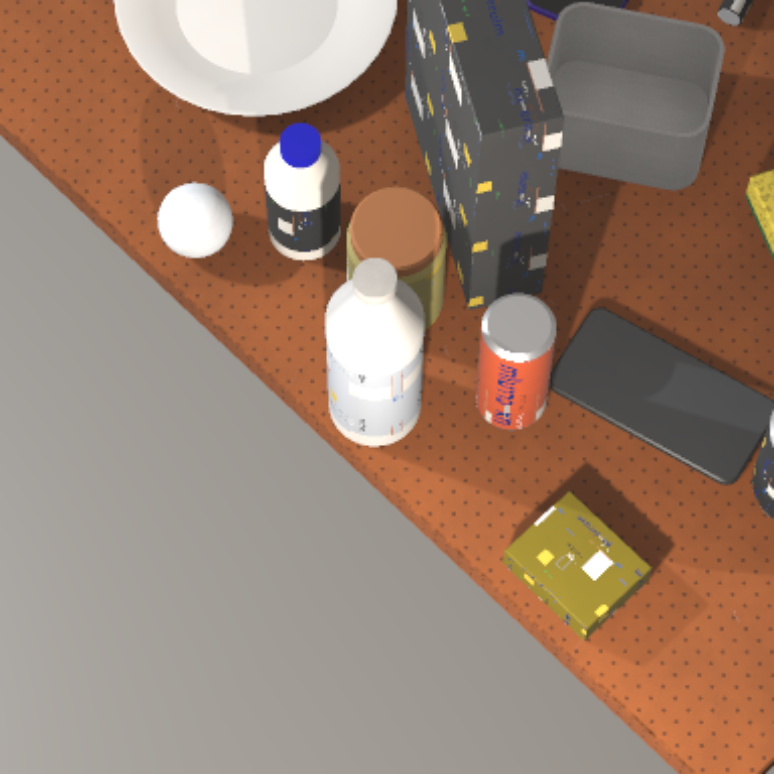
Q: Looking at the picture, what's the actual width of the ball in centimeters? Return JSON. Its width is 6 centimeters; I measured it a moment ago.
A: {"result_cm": 6}
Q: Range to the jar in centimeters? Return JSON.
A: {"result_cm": 223}
